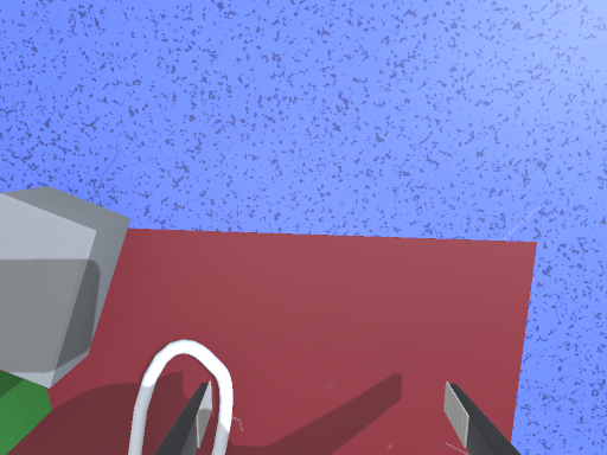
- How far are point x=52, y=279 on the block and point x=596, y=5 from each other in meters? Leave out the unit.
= 0.205
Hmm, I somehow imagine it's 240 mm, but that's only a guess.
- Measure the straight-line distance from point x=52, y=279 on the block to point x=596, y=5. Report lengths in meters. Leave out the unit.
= 0.205
